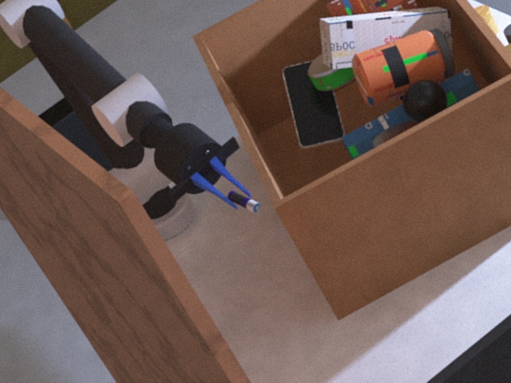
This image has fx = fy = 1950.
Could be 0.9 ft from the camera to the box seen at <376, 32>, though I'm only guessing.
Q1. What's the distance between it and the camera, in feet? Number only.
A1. 9.8

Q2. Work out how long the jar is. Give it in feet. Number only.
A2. 0.5

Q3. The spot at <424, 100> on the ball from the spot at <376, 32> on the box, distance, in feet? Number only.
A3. 0.6

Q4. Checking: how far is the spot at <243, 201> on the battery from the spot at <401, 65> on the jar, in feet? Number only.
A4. 1.2

